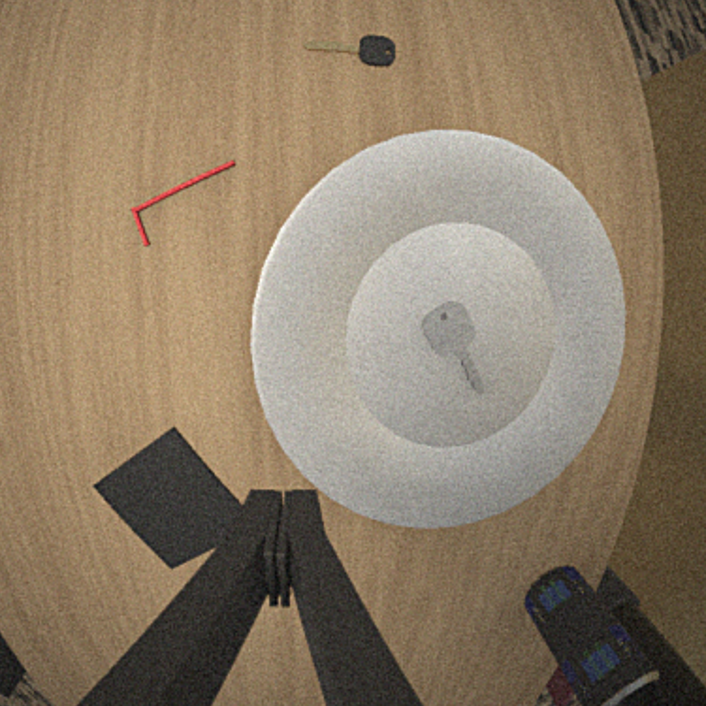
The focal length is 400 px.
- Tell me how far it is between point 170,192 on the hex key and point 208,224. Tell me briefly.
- Roughly 28 mm in a straight line.
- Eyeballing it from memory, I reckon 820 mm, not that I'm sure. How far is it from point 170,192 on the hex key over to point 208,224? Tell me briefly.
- Roughly 28 mm in a straight line.
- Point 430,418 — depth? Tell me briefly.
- Estimated at 224 mm.
